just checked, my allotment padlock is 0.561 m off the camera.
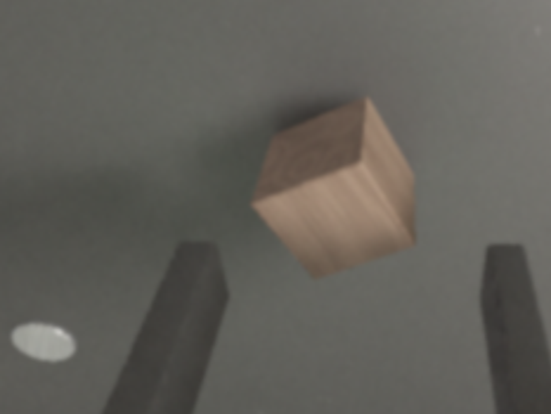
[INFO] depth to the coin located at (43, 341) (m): 0.232
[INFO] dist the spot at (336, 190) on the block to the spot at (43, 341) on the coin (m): 0.149
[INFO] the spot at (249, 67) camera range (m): 0.143
